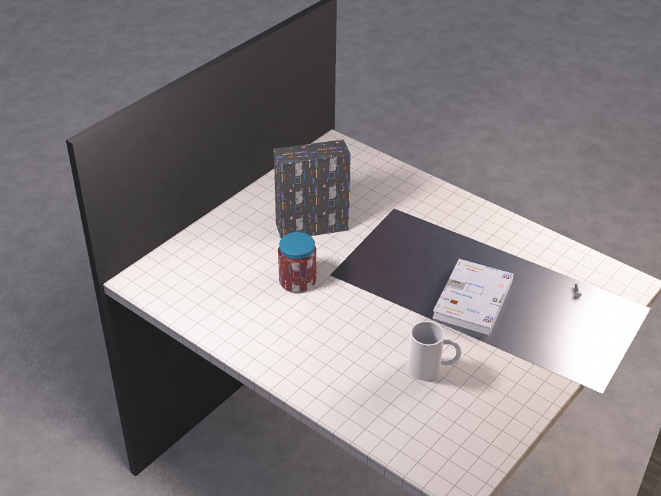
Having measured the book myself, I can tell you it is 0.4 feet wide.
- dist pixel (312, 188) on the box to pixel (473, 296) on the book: 1.3 feet
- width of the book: 0.4 feet
